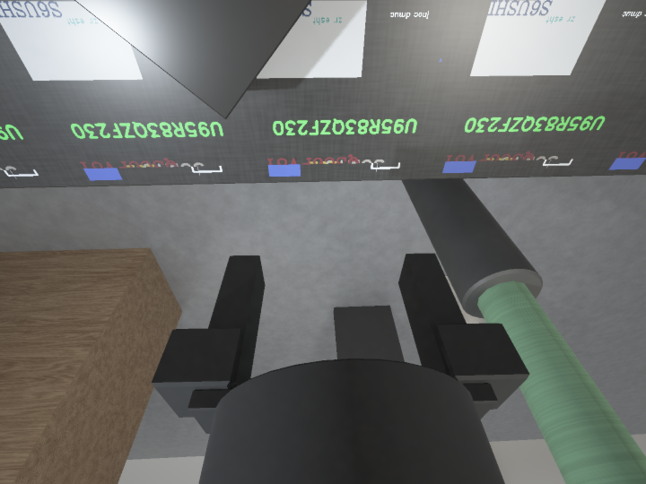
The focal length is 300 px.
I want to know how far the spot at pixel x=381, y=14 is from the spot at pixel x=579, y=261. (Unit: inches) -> 81.9in
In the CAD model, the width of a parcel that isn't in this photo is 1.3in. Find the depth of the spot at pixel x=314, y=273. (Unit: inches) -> 65.9in
